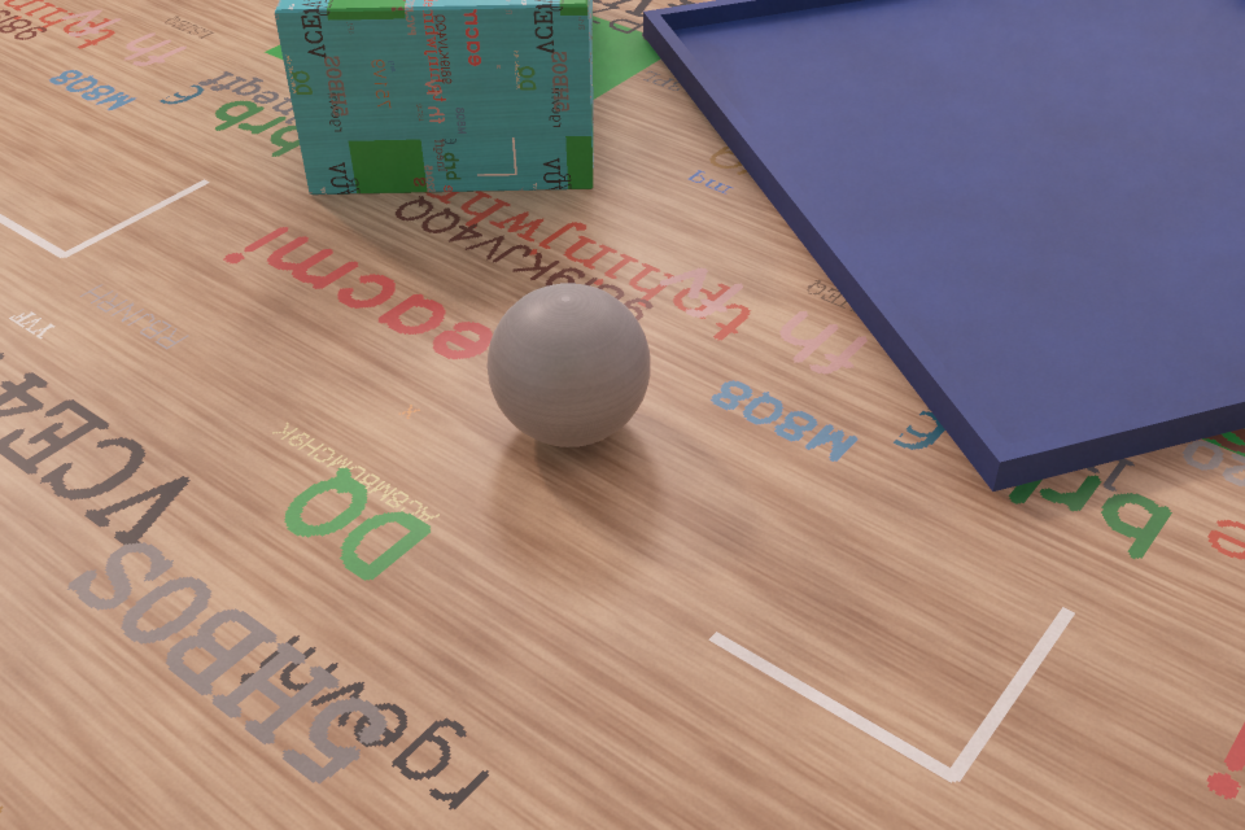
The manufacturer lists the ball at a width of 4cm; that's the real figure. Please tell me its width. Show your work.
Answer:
Actual span = 4.0 cm (given)
So the width is 4.0 cm.
